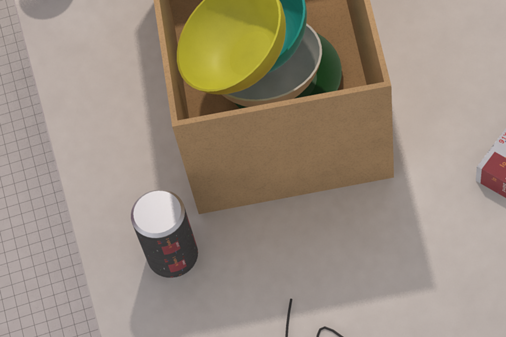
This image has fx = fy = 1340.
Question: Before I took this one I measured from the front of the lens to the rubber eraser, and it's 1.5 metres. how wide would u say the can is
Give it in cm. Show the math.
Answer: Distance from the camera: about 162.8 cm
Edge pixels: (139, 242), (190, 225)
Apparent size = sqrt((190 - 139)^2 + (242 - 225)^2) = 54 px
Real size = distance from the camera * apparent size / focal length = 162.8 * 54 / 1340 = 6.6 cm
